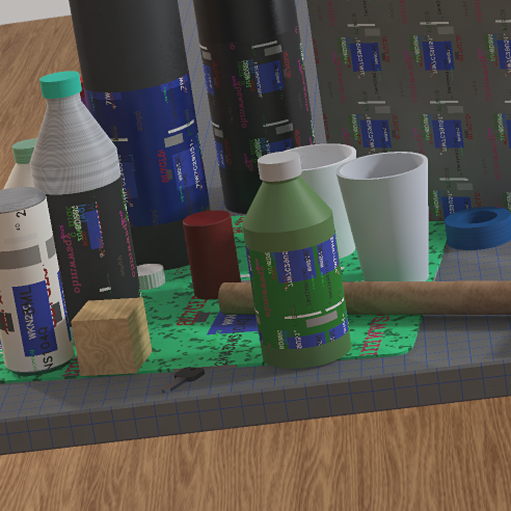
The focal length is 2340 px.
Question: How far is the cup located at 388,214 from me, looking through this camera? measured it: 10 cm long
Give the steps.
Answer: True size ≈ 10.0 cm (as stated)
Edge pixels: (381, 153), (383, 281)
Size in pixels = √((383 − 381)² + (281 − 153)²) = 128 px
Depth = focal length × true size ÷ size in pixels = 2340 × 10.0 ÷ 128 = 182.8 cm
